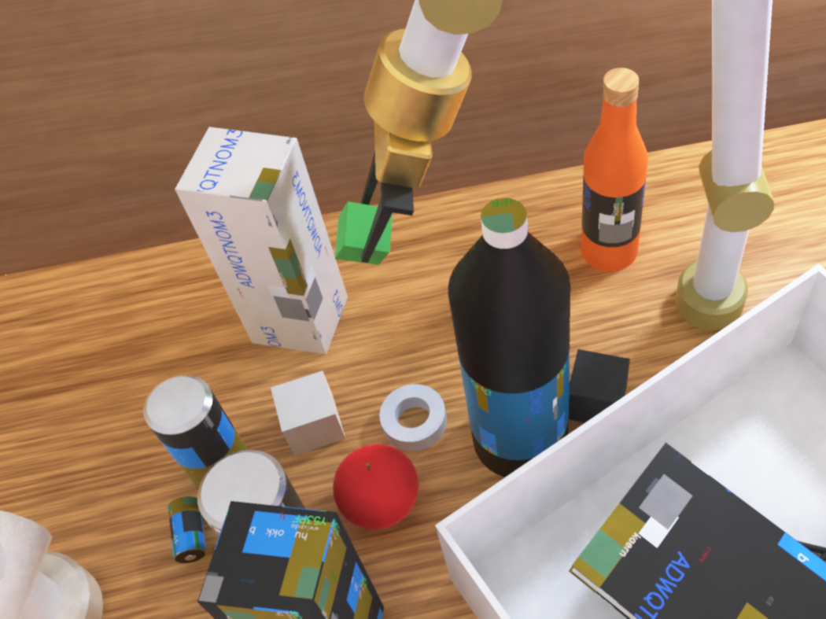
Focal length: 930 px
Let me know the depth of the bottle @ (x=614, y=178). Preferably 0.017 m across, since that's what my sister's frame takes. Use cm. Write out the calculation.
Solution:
Actual size ≈ 5.7 cm
Edges: (584, 168), (646, 170)
Size in pixels = sqrt((646 - 584)^2 + (170 - 168)^2) = 62 px
Depth = focal length * actual size / size in pixels = 930 * 5.7 / 62 = 85.5 cm
